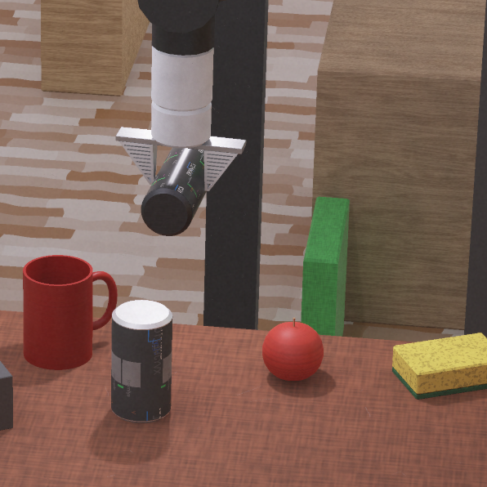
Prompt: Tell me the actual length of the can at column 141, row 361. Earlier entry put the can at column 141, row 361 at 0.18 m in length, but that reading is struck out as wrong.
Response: Around 0.13 m long.

